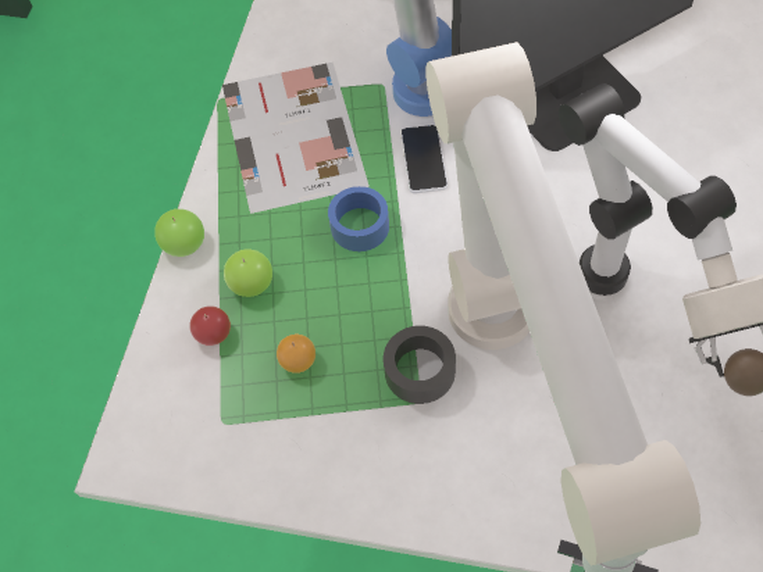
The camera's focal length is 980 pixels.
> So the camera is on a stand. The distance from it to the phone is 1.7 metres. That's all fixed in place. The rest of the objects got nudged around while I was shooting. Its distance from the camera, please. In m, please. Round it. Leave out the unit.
1.7
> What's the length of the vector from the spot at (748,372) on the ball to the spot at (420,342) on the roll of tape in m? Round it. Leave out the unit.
0.5
